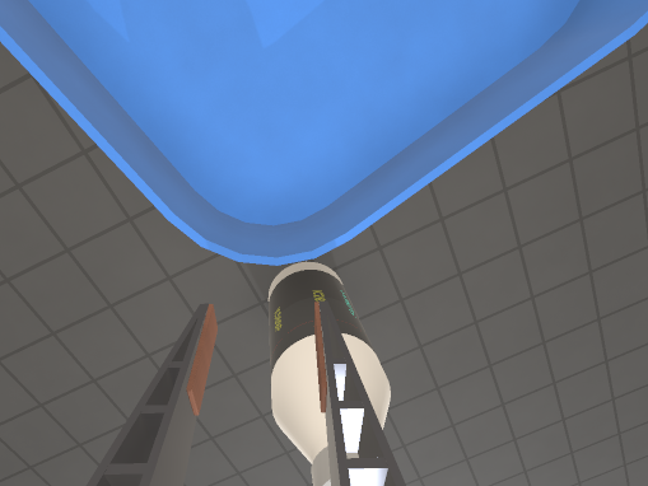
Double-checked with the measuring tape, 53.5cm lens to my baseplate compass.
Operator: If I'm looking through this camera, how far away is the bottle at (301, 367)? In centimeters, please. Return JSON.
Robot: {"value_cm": 16.8}
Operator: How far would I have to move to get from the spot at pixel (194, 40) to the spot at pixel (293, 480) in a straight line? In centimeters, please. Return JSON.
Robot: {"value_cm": 38.1}
